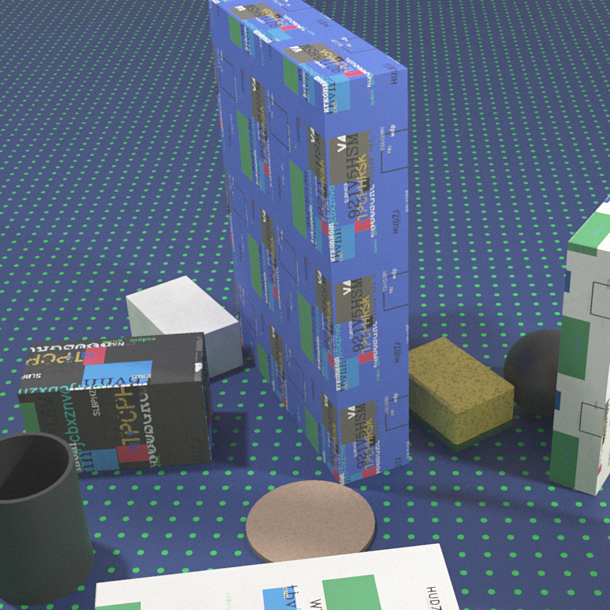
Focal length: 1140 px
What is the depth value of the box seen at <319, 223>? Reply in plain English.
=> The depth of the box seen at <319, 223> is 28.3 in.
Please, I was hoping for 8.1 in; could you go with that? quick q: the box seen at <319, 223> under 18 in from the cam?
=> no
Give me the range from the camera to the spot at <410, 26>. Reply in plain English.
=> The spot at <410, 26> sits 66.4 in from the camera.
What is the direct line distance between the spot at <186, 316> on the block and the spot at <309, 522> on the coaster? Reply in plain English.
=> The 3D distance between the spot at <186, 316> on the block and the spot at <309, 522> on the coaster comes to 9.3 in.
